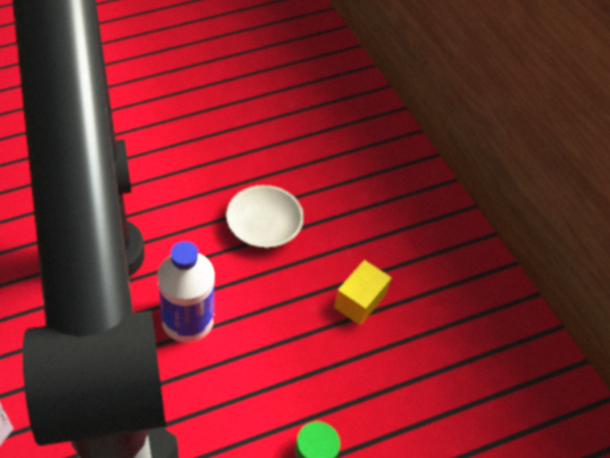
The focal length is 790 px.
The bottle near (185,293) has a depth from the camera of 882 millimeters.
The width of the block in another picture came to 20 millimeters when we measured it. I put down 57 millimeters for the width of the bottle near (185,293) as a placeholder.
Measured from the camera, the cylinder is 858 millimeters away.
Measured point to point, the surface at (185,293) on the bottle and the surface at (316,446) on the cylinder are 219 millimeters apart.
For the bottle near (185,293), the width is 60 millimeters.
